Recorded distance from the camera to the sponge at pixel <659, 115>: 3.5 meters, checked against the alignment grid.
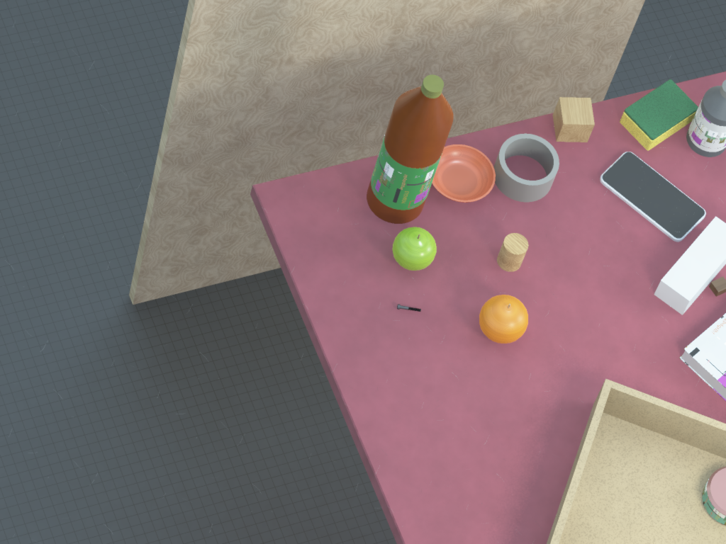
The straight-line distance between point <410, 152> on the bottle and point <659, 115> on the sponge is 0.4 meters.
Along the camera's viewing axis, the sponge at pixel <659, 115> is 3.5 meters out.
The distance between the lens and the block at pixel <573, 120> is 3.5 meters.
